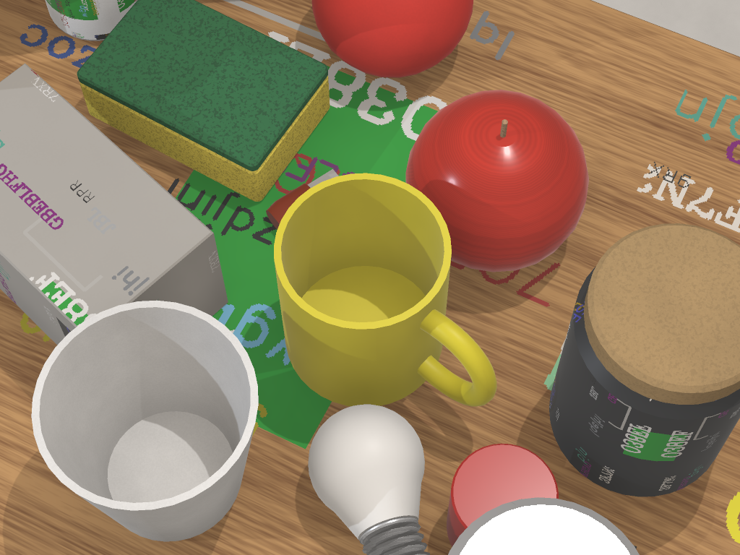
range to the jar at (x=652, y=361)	52 cm
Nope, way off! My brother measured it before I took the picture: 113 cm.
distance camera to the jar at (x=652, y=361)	113 cm
